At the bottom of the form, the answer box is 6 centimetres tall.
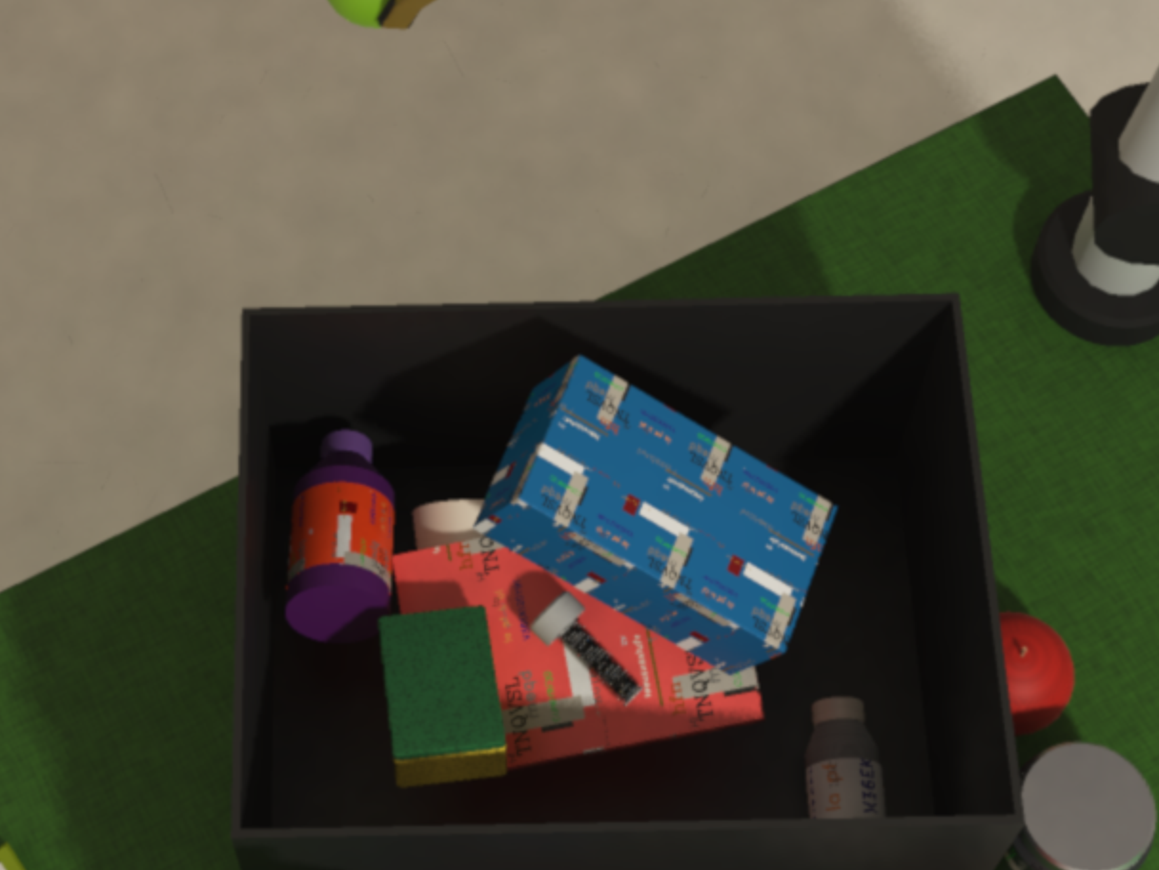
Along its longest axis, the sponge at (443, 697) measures 10 centimetres.
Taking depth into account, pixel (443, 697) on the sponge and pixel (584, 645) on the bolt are 9 centimetres apart.
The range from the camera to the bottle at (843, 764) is 150 centimetres.
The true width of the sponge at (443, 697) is 6 centimetres.
